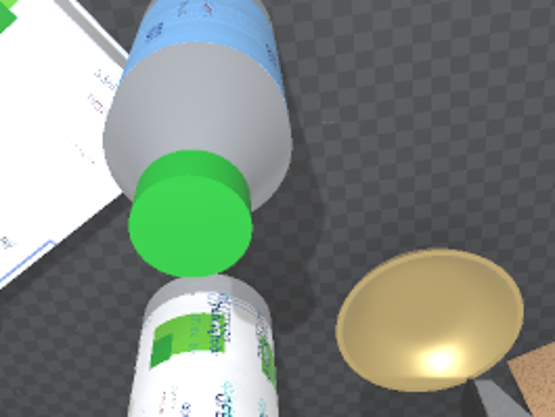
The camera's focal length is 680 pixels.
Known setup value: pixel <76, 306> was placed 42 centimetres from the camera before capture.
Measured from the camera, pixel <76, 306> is 42 centimetres away.
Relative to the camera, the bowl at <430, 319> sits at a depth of 43.5 centimetres.
